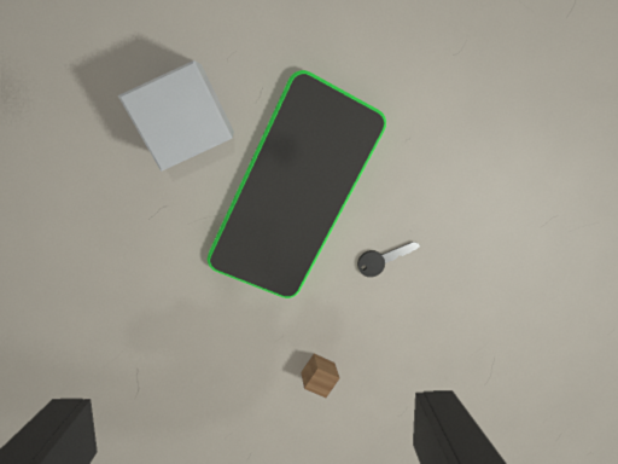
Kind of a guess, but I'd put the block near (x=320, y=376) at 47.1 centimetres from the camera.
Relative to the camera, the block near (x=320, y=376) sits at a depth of 31.3 centimetres.
